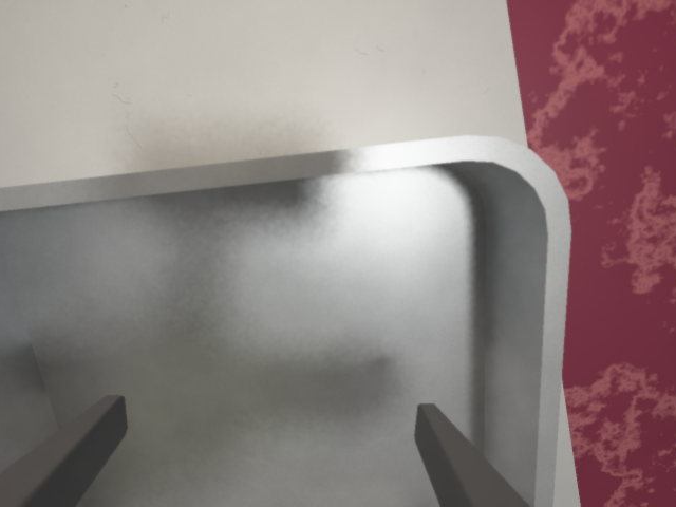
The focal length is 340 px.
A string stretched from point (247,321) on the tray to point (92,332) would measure 6.6 cm.
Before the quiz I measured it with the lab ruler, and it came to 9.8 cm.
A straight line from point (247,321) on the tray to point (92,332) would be 9.8 cm long.
